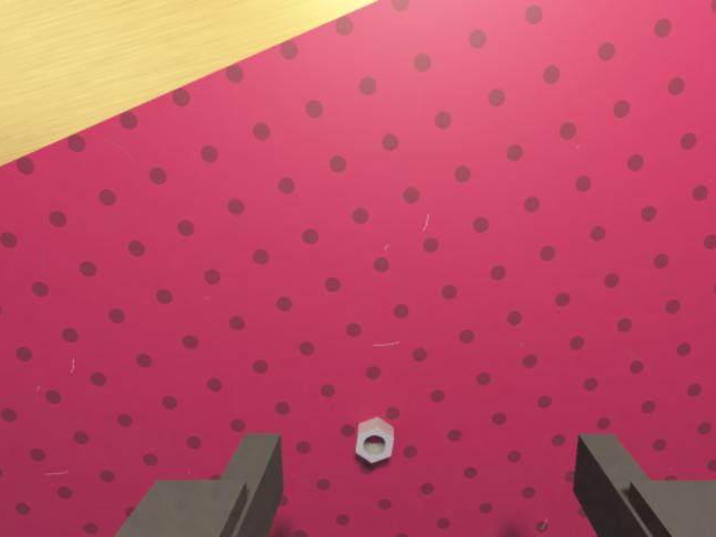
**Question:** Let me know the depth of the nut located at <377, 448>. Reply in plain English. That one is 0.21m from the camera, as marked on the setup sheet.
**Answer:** The nut located at <377, 448> is at a depth of 0.21m.

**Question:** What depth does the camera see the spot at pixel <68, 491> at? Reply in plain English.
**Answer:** The distance from the camera to the spot at pixel <68, 491> is 0.226m.

